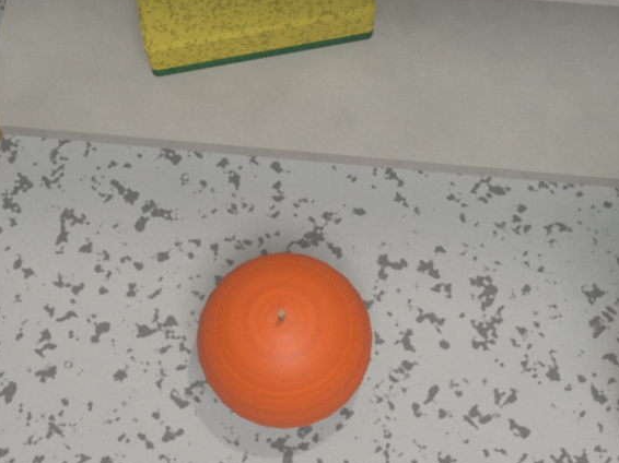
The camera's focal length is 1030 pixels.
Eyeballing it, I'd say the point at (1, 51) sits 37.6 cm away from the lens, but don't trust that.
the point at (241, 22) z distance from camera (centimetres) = 48.5
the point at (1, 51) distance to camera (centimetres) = 51.3
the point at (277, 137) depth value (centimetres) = 49.6
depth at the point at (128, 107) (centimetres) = 50.2
